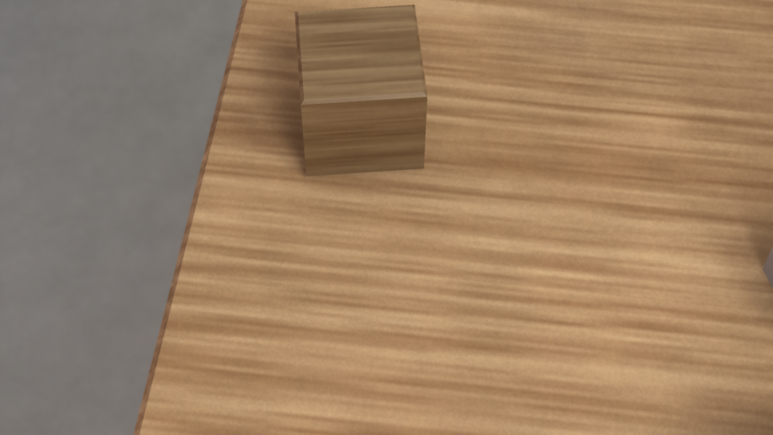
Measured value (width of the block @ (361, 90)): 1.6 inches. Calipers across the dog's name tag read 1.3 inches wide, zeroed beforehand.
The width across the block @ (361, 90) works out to 1.6 inches.
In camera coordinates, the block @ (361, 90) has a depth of 16.8 inches.
